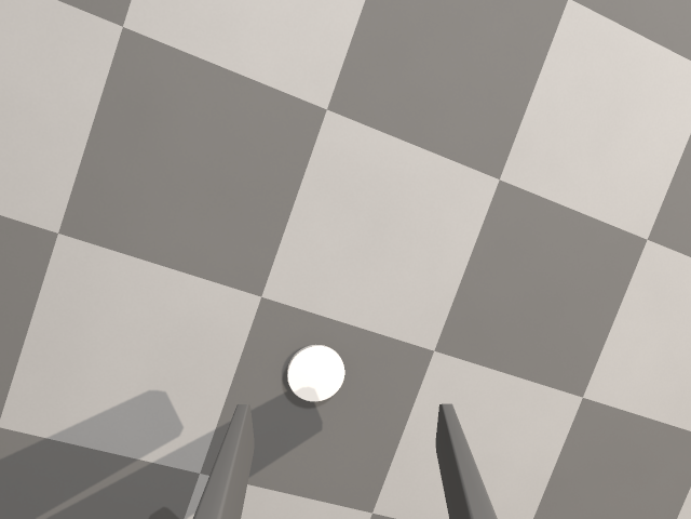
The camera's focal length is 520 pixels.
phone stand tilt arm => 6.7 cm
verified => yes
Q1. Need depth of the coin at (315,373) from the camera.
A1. 16.4 cm

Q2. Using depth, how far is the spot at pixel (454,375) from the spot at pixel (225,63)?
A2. 12 cm

